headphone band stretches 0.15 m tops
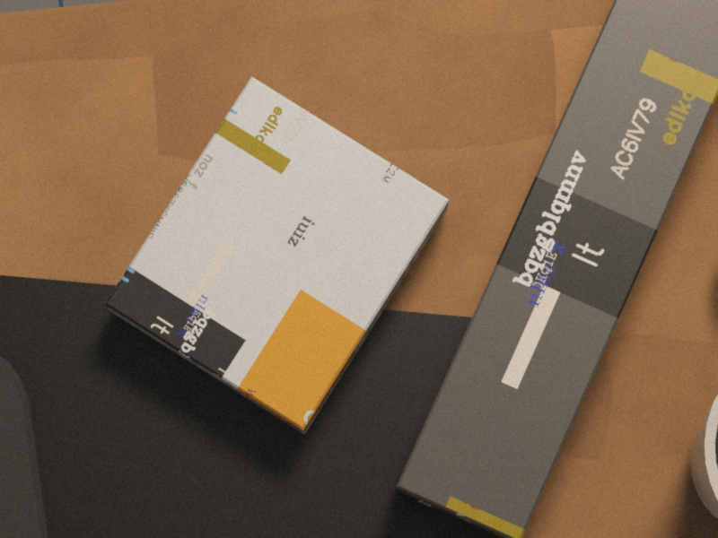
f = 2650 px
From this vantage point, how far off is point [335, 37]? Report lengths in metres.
about 0.88 m
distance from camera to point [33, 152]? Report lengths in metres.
about 0.88 m
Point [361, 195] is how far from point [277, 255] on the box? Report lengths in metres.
about 0.03 m
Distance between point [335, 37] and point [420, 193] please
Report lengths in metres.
about 0.07 m
